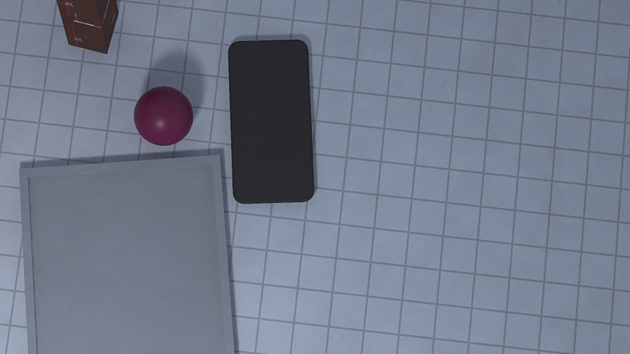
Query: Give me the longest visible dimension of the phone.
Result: Approx. 0.16 m.
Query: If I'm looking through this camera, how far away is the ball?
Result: Approx. 1.63 m.
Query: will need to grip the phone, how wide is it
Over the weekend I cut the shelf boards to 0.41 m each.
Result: Approx. 0.08 m.
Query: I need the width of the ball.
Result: Approx. 0.06 m.
